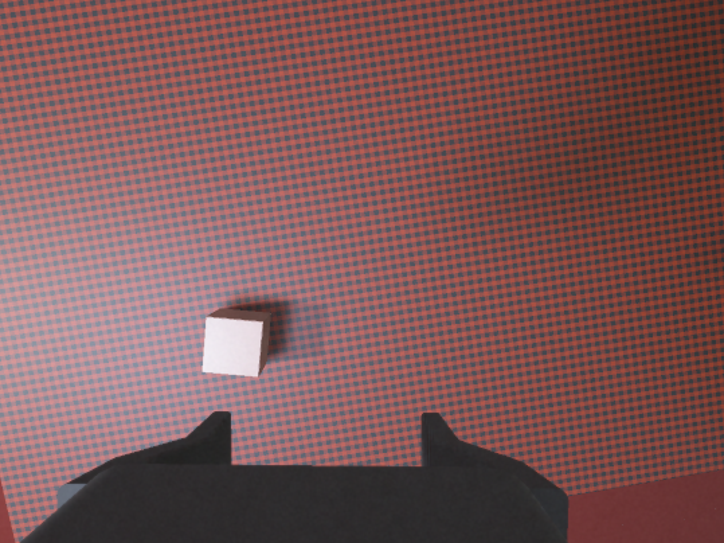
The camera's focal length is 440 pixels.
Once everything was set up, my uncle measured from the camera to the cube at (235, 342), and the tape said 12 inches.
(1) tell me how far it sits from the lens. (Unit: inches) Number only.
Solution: 12
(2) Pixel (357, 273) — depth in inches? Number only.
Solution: 13.7
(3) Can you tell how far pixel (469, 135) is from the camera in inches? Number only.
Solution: 13.6
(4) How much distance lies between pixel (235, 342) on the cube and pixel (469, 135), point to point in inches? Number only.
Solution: 9.2
